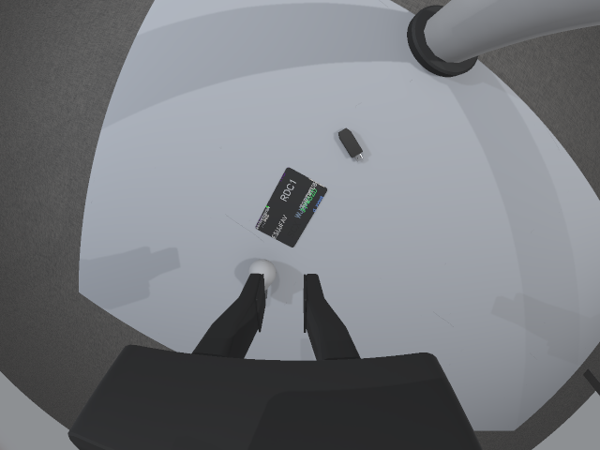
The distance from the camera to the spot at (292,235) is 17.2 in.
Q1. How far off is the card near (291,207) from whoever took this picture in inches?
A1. Roughly 16.6 in

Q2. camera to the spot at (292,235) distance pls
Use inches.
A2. 17.2 in

